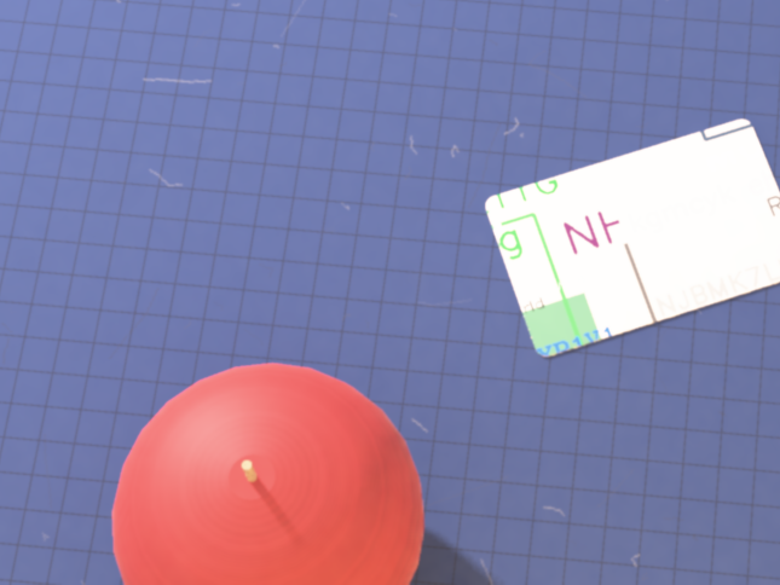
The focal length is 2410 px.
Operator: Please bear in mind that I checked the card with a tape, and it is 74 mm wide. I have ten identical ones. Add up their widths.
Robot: 740 mm
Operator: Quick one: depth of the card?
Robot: 1005 mm
